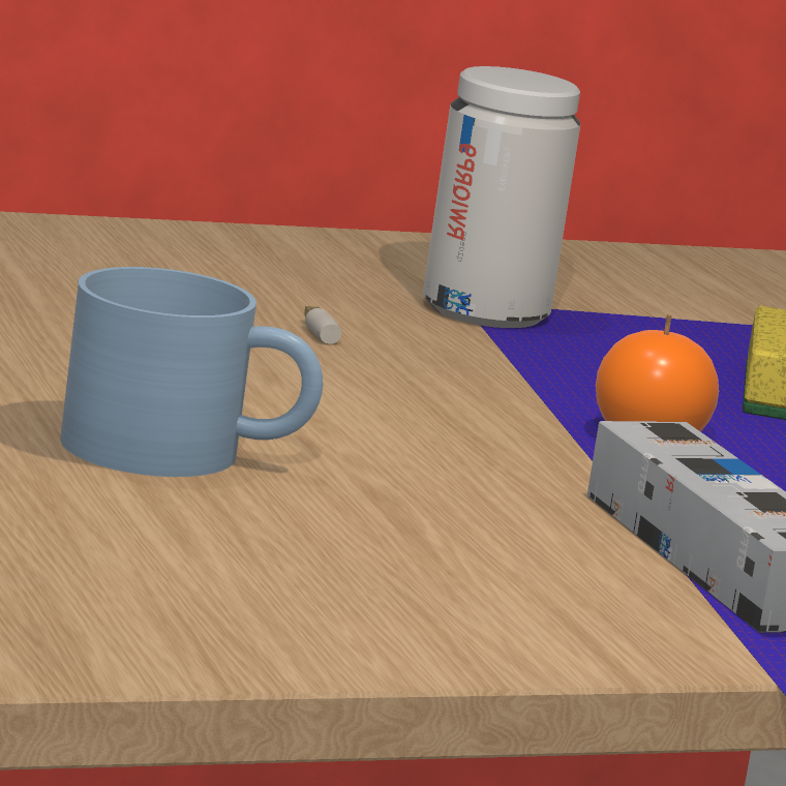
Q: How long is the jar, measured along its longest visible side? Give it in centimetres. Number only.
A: 15
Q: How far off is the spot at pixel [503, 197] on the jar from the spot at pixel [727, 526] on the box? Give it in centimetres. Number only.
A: 42
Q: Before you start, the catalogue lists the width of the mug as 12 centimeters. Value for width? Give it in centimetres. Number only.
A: 12
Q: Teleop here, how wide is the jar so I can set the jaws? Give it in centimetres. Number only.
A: 8
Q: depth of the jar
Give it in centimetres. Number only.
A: 181
